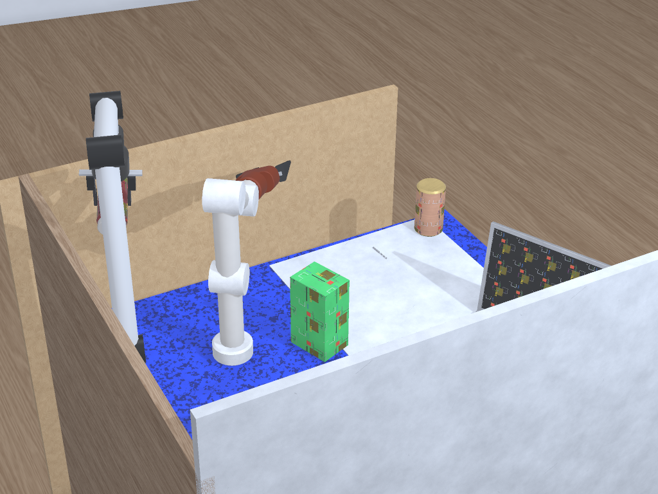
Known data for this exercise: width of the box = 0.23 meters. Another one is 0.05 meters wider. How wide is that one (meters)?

0.28

